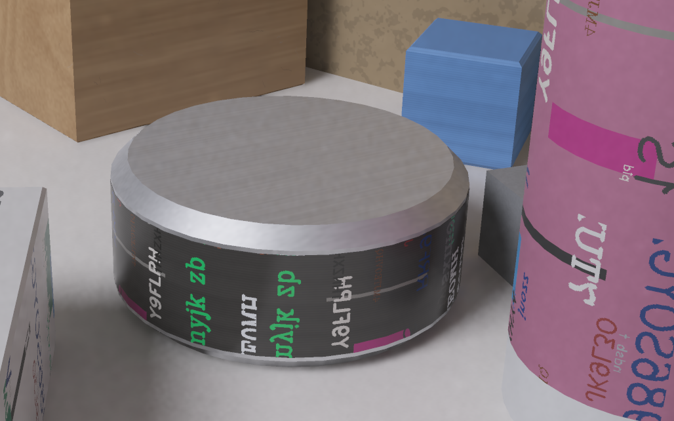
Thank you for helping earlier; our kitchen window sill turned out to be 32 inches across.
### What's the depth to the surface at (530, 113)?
15.5 inches

